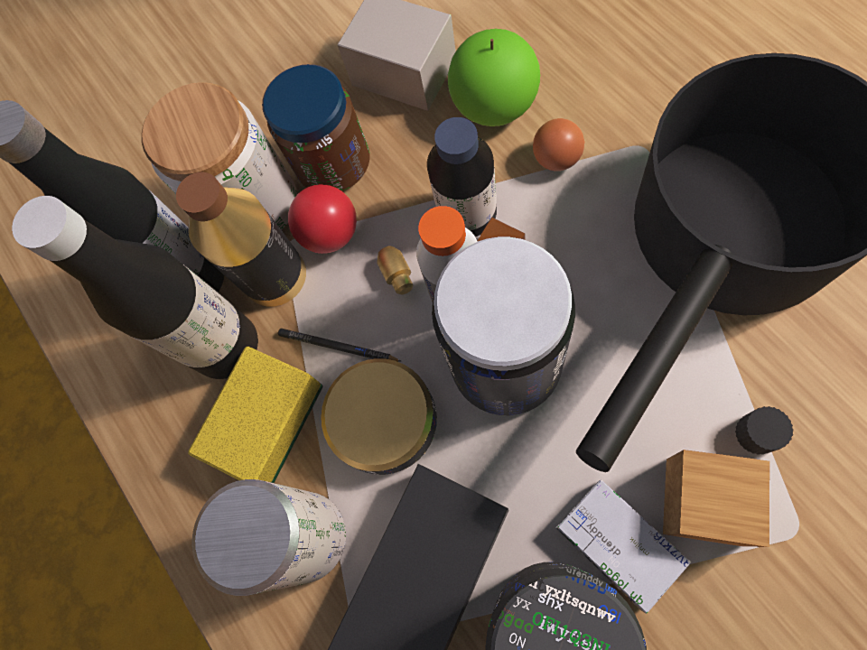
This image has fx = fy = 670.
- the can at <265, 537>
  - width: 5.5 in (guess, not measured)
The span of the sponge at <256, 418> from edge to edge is 2.6 in.
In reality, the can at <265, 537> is 2.5 in wide.
